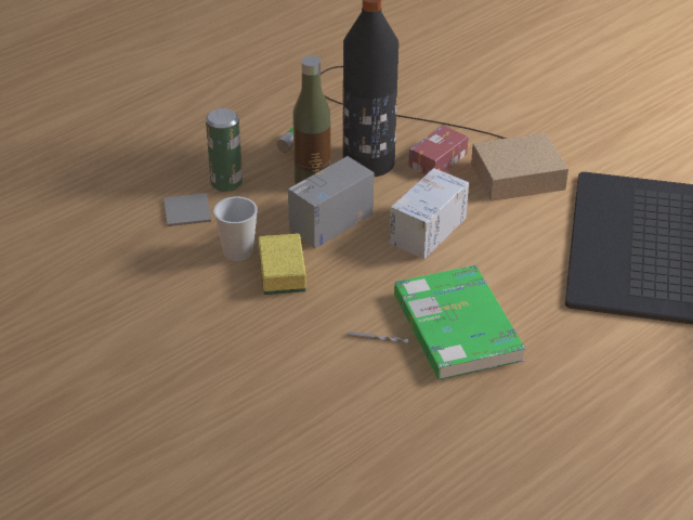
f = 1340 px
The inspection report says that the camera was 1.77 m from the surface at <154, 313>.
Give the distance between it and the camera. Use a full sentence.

Along the camera's viewing axis, the surface at <154, 313> is 1.77 m out.

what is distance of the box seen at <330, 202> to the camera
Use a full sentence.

Relative to the camera, the box seen at <330, 202> sits at a depth of 1.85 m.

